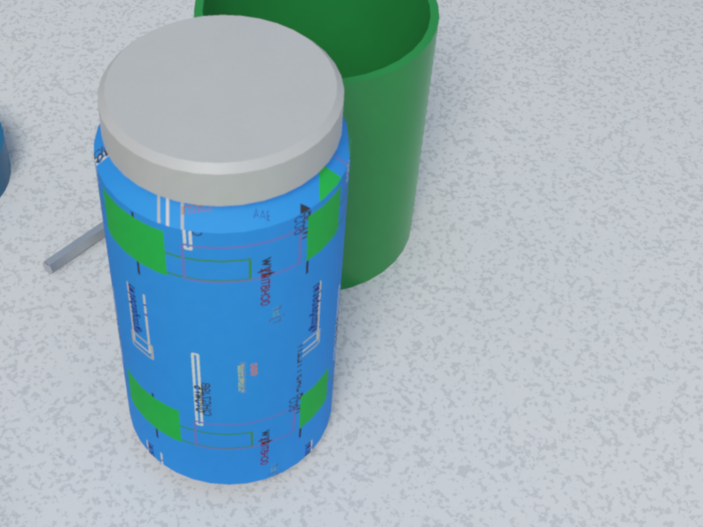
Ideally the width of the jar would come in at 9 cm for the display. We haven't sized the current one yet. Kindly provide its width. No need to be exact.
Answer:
approximately 7 cm
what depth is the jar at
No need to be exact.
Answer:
approximately 31 cm
